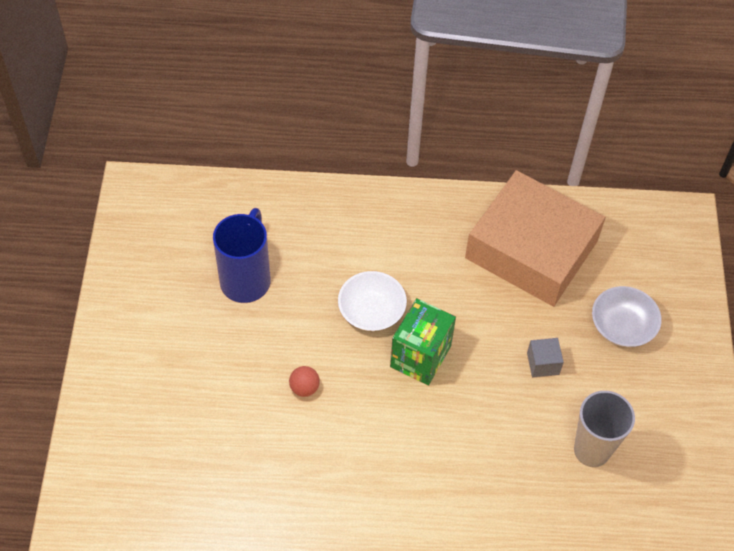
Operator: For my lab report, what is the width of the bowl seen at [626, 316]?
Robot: 0.09 meters
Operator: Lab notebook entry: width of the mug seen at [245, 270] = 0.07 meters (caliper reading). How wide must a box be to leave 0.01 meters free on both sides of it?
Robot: 0.09 meters
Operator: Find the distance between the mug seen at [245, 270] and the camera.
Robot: 1.69 meters
